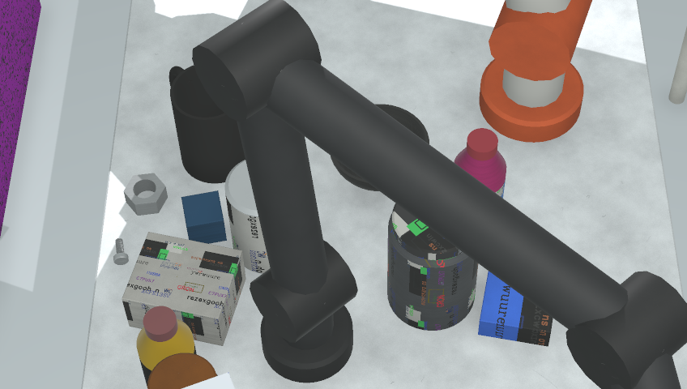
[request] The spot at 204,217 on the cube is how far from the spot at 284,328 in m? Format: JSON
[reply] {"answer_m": 0.19}
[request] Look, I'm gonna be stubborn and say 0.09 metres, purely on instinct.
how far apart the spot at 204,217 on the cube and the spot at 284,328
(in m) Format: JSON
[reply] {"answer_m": 0.19}
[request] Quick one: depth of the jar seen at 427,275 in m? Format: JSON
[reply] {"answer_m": 1.33}
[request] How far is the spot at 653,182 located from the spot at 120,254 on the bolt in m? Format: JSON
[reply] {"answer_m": 0.57}
